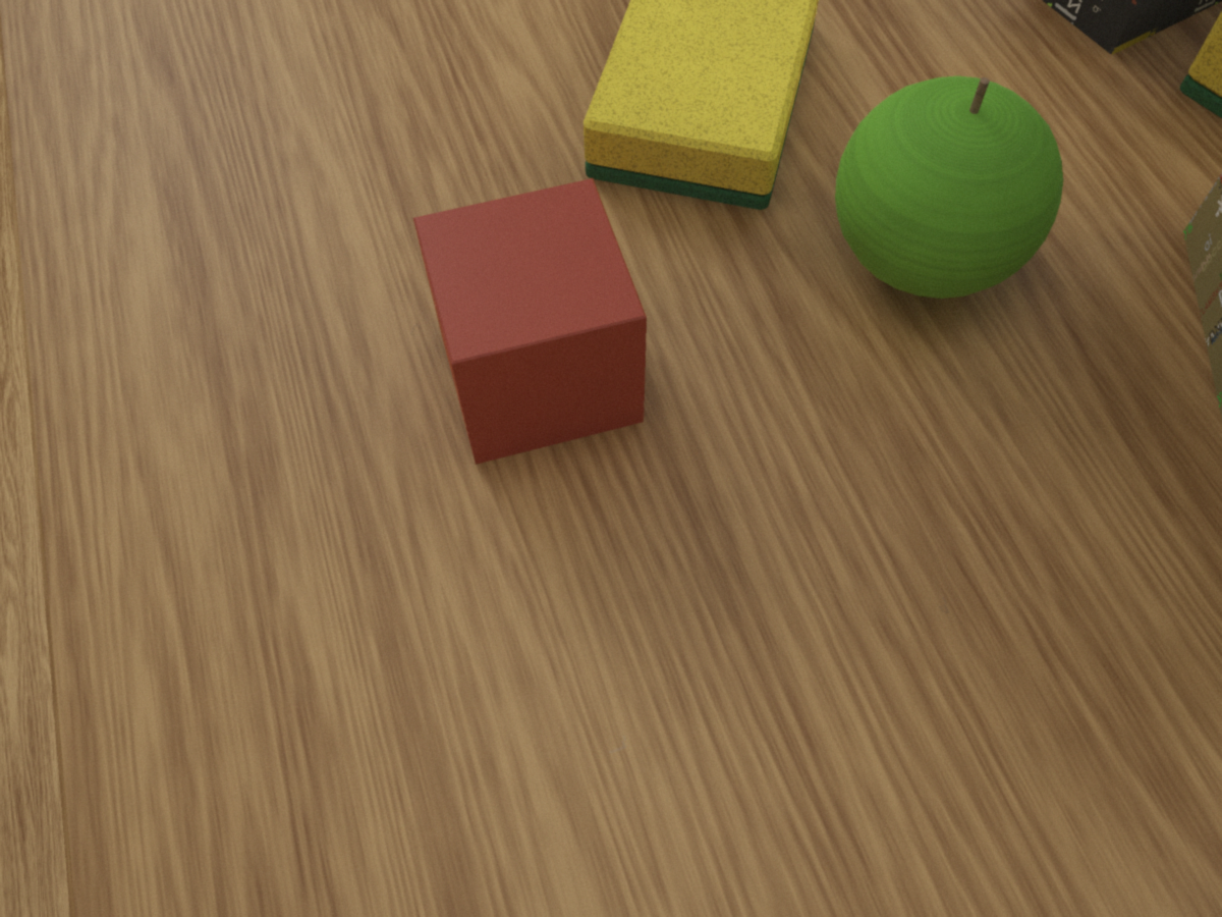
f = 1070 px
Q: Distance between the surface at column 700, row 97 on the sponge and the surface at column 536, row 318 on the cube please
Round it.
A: Approx. 12 cm.
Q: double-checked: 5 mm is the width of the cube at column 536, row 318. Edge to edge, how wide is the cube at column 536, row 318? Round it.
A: I think there's been a mix-up: it looks like 5 cm, not 5 mm.
